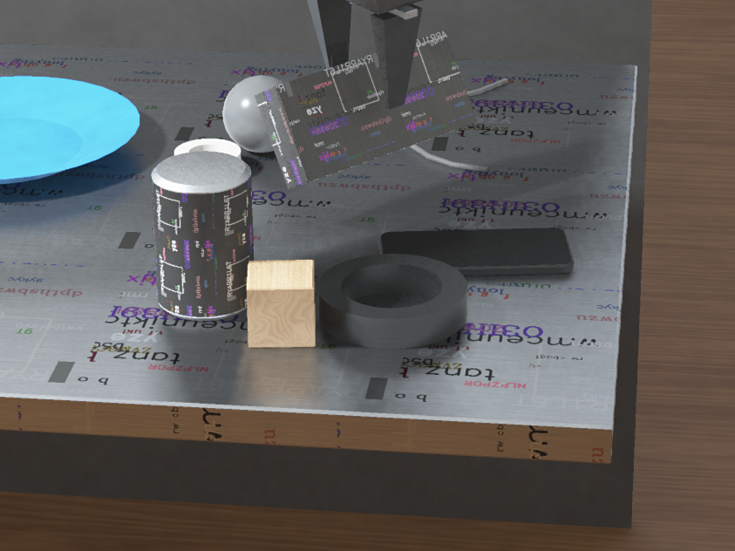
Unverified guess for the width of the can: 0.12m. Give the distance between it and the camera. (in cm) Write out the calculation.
Actual span ≈ 7.2 cm
Endpoints: (155, 238), (252, 233)
Apparent span = √((252 - 155)² + (238 - 233)²) = 97 px
Focal length ≈ 2420 px
Distance = focal length × actual span / apparent span = 2420 × 7.2 / 97 = 179.6 cm
